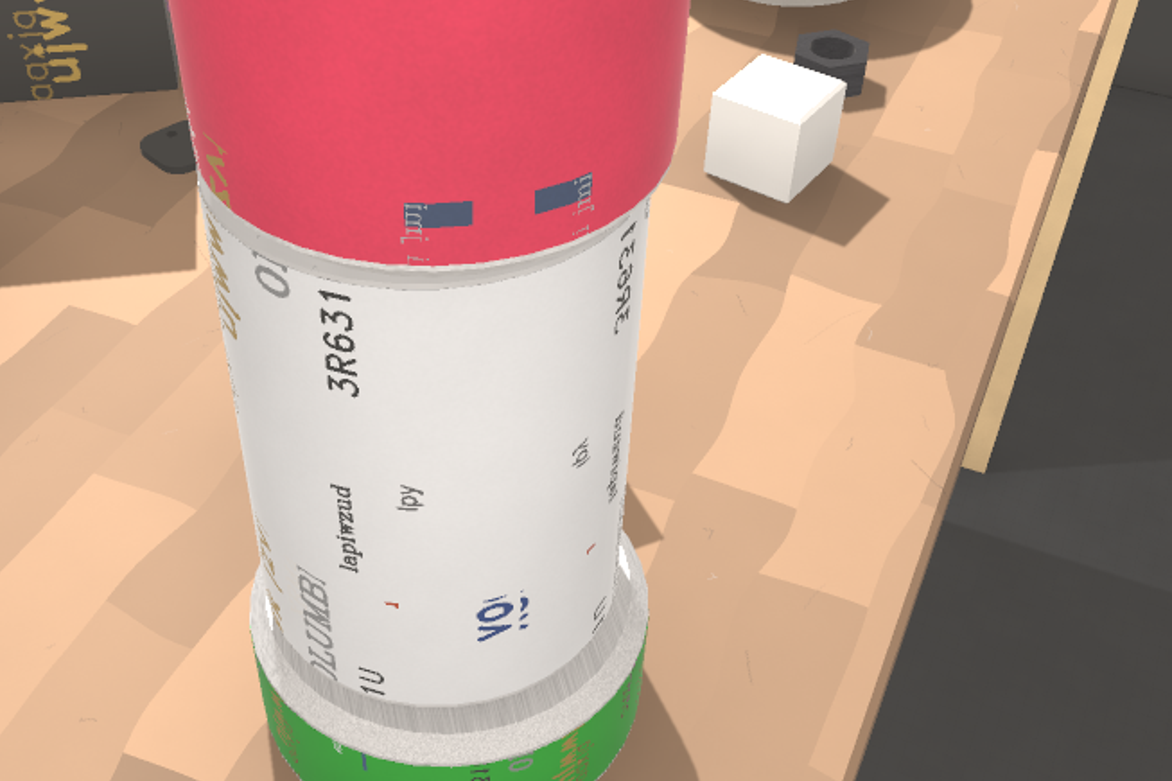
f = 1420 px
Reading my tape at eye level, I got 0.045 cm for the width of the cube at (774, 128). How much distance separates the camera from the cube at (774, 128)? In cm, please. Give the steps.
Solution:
0.045 cm can't be right, so I'll go by the picture.
Physical size ≈ 4.5 cm
Endpoints: (710, 107), (833, 148)
Size in the image = sqrt((833 - 710)^2 + (148 - 107)^2) = 130 px
Distance from the camera = focal length * physical size / size in the image = 1420 * 4.5 / 130 = 49.2 cm
